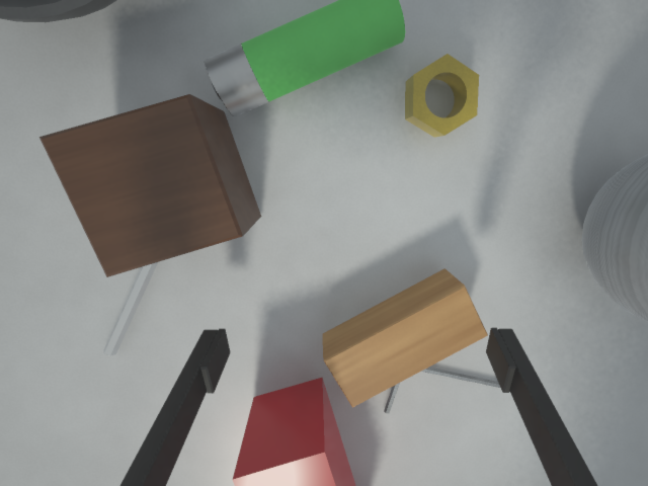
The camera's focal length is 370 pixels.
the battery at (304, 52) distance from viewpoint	12.9 centimetres
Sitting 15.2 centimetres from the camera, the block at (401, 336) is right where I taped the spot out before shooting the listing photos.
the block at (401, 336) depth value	15.2 centimetres
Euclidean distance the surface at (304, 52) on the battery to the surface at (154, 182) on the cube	6.7 centimetres
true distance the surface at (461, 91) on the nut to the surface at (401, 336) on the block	10.3 centimetres
